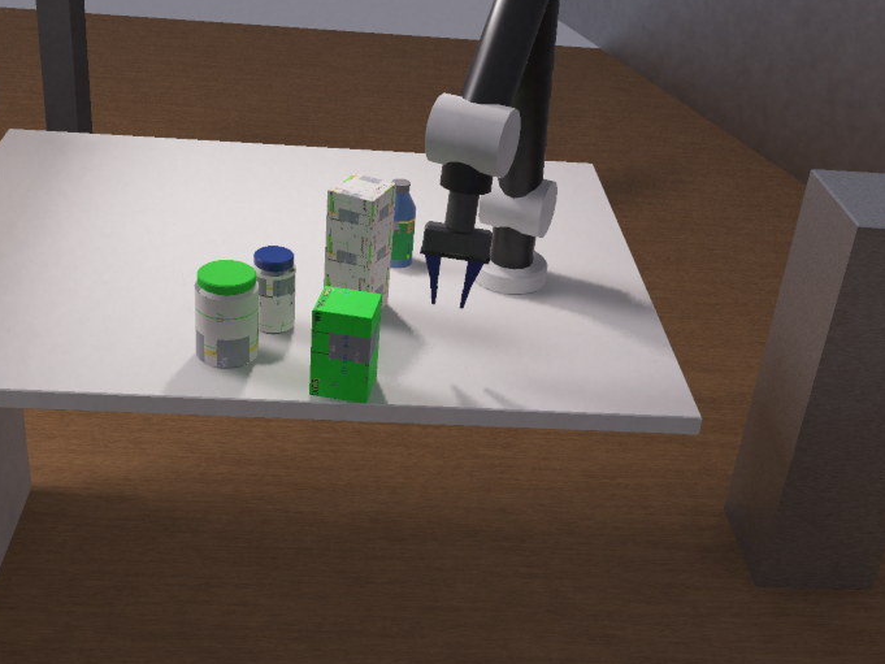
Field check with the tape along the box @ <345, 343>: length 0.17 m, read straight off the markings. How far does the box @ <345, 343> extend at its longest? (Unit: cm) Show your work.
Real size ≈ 17.0 cm (from the question)
There's nothing to calculate: the length is 17.0 cm.
